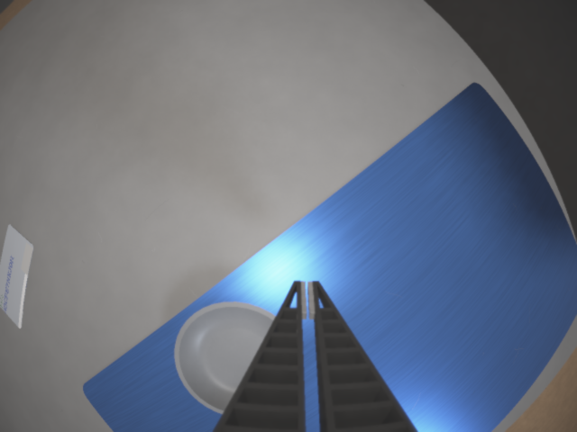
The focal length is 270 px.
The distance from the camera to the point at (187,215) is 165 millimetres.
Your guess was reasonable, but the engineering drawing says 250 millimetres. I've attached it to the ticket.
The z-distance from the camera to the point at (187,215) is 250 millimetres.
